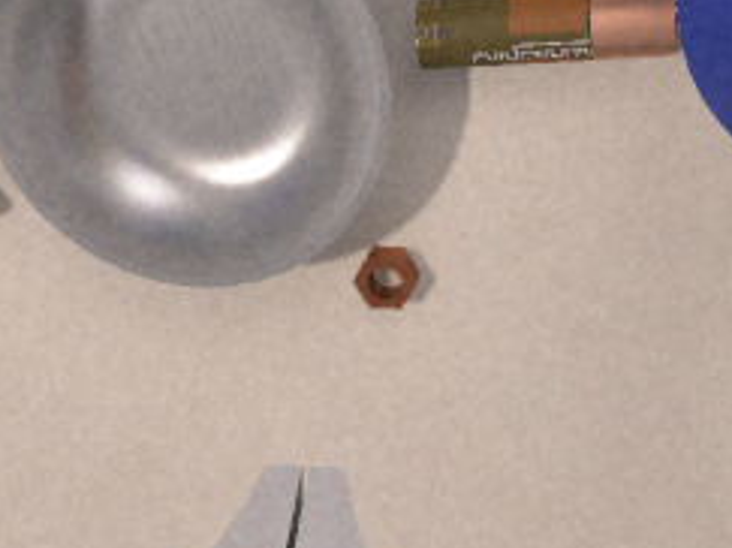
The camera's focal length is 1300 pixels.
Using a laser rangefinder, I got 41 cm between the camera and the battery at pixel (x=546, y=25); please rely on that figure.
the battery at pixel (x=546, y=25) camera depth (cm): 41
